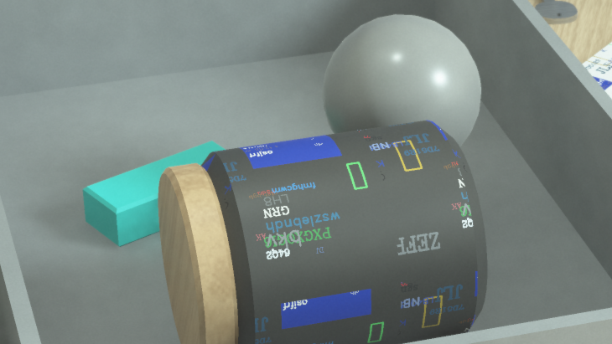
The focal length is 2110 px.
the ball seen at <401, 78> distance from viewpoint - 85.5 cm.
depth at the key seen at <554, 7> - 112.1 cm.
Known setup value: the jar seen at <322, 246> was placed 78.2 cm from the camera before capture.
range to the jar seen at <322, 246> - 78.2 cm.
